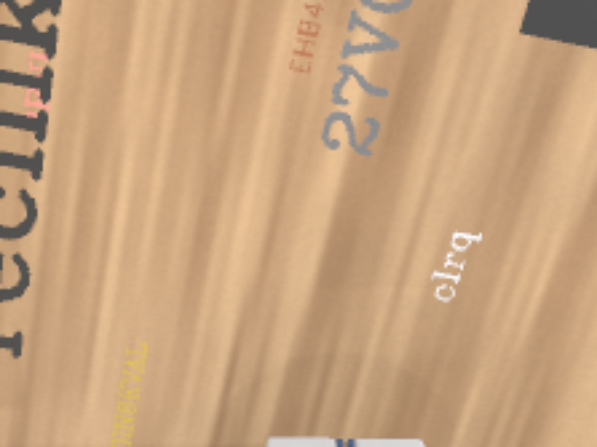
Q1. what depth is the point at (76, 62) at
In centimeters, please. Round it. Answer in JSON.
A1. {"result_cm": 12}

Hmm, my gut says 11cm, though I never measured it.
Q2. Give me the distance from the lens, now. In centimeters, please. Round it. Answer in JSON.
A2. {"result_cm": 12}

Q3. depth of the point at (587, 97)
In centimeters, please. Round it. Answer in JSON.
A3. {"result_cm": 13}

